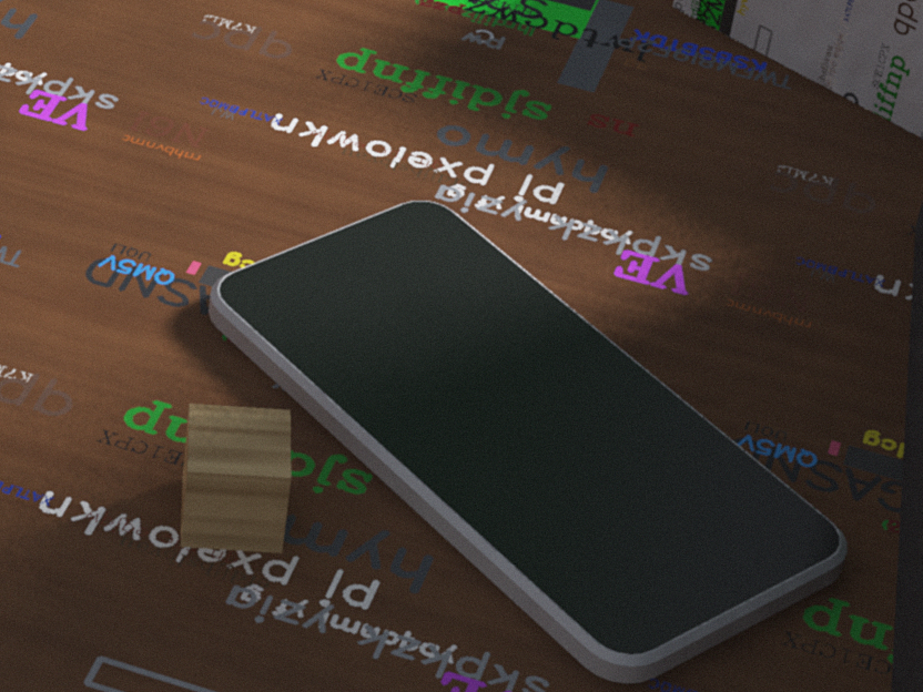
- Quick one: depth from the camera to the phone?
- The phone sits about 0.681 meters away.
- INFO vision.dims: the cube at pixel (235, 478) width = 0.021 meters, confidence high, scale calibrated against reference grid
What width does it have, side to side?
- No need to estimate: it's 0.021 meters.
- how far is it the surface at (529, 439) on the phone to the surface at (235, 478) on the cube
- 0.07 meters
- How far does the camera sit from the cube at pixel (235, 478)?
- The camera is 0.607 meters from the cube at pixel (235, 478).
